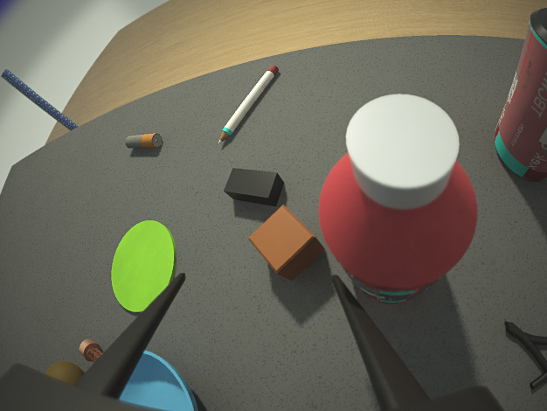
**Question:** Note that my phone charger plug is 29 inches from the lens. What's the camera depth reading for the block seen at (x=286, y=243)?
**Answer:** around 7.1 inches

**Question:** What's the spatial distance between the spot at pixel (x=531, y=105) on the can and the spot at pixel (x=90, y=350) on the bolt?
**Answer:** around 17.2 inches

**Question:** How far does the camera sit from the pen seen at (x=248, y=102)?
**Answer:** around 11.5 inches

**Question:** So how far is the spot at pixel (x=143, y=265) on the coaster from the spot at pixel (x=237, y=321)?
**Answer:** around 4.8 inches

